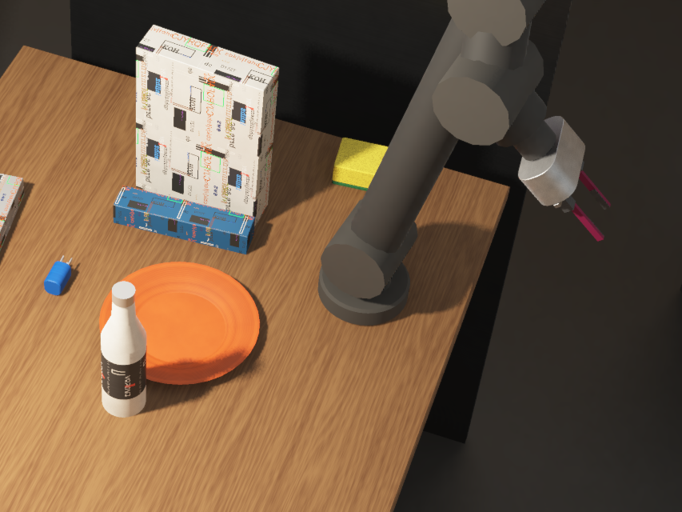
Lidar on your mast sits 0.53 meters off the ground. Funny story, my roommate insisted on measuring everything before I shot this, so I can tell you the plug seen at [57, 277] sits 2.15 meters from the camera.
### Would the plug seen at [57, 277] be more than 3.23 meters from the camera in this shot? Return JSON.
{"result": false}

